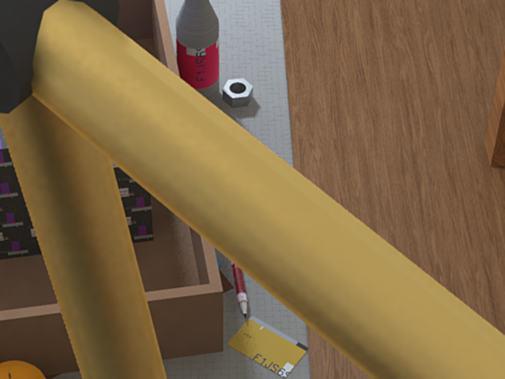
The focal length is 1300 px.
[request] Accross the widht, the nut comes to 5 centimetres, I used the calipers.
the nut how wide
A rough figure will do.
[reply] 5 centimetres
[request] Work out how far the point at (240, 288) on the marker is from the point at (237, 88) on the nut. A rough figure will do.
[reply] about 44 centimetres
